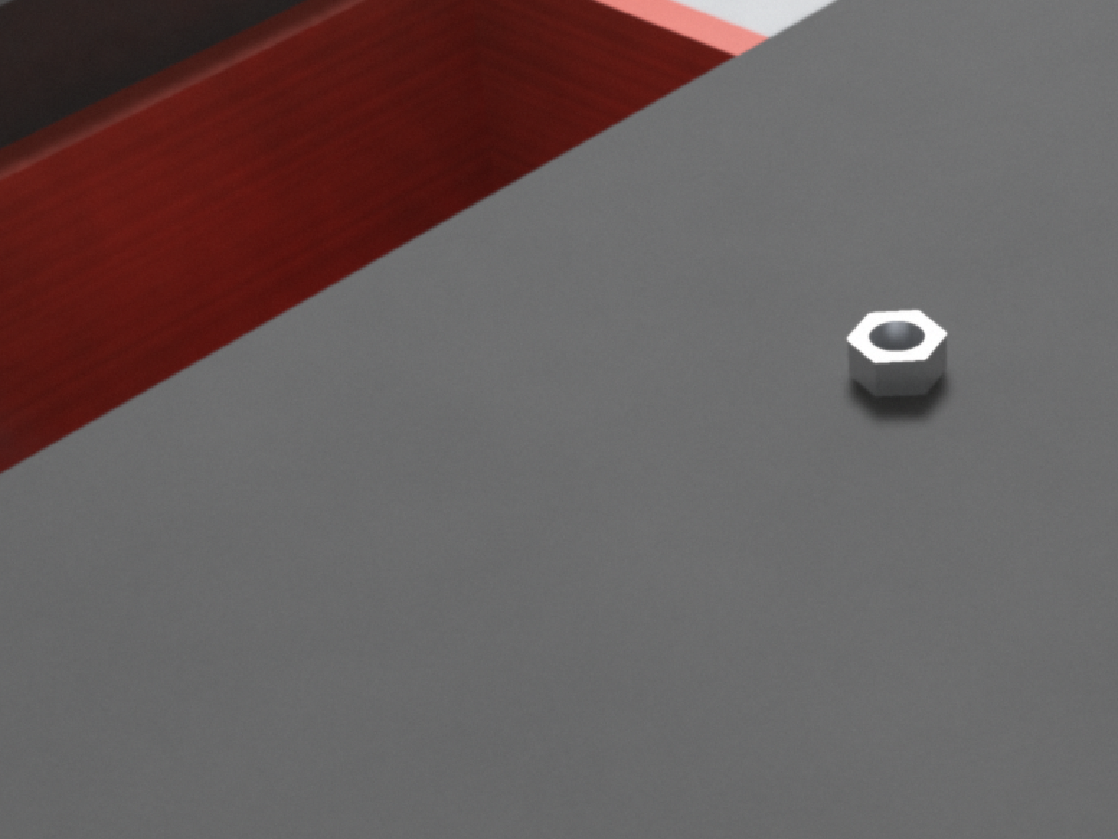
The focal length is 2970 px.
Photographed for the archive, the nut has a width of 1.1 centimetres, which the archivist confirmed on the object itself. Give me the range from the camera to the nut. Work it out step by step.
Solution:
True size = 1.1 cm (given)
Opposite edges: (849, 357), (946, 351)
Size in the image = sqrt((946 - 849)^2 + (357 - 351)^2) = 97 px
Depth = focal length * true size / size in the image = 2970 * 1.1 / 97 = 33.7 cm
